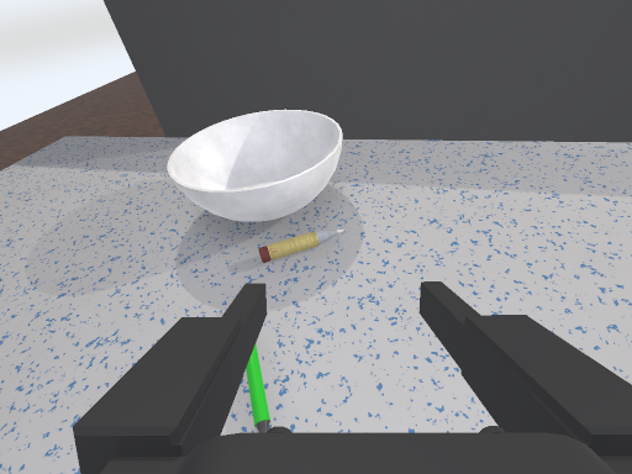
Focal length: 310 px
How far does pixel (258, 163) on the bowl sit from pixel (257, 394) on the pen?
302 mm
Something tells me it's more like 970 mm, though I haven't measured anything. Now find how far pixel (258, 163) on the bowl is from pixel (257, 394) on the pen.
302 mm
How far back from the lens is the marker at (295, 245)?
300 mm
